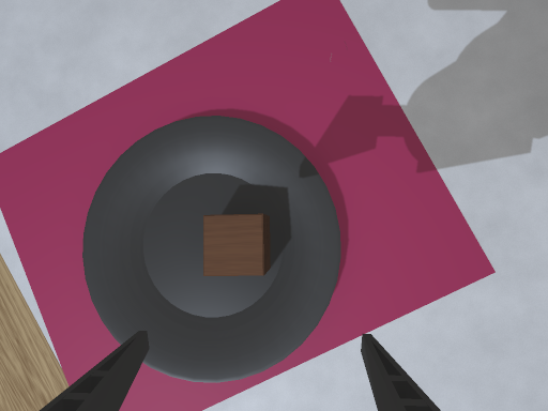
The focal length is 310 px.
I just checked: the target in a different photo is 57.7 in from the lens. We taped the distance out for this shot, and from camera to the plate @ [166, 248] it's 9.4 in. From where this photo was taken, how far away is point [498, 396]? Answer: The depth is 8.3 in.
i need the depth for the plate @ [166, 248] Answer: You said it's 9.4 in.
